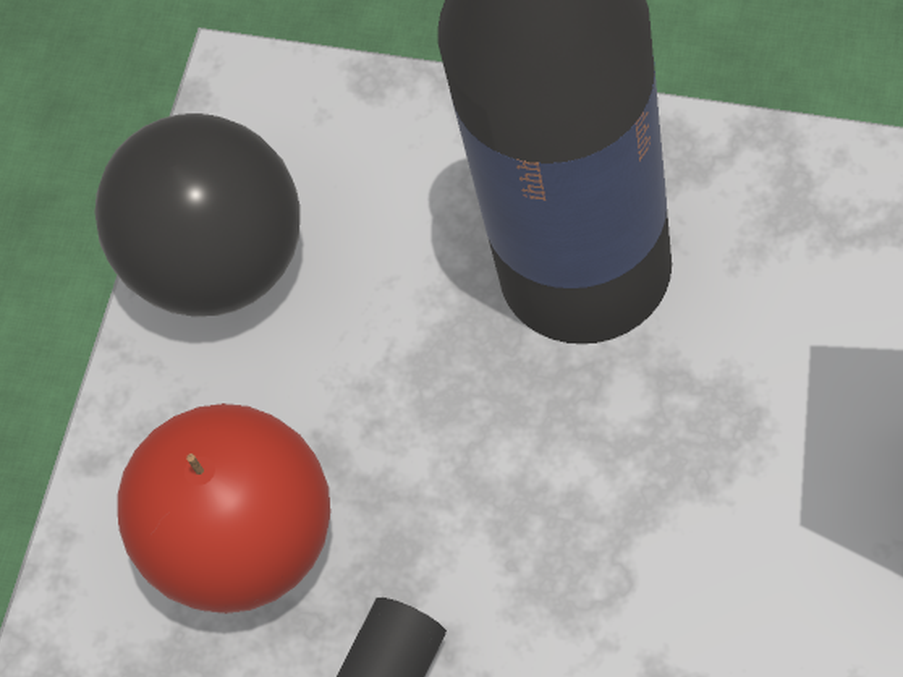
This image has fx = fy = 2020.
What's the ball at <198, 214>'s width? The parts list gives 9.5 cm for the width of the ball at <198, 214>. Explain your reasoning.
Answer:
Actual span ≈ 9.5 cm (as stated)
So the width is 9.5 cm.
